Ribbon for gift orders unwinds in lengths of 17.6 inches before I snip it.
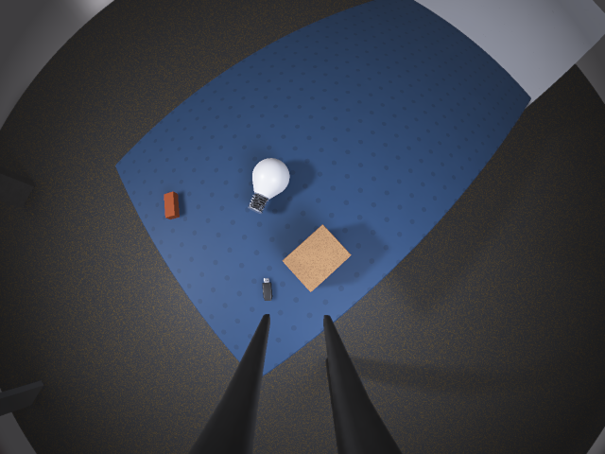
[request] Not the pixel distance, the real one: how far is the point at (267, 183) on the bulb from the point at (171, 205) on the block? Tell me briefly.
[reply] It comes to 7.4 inches.
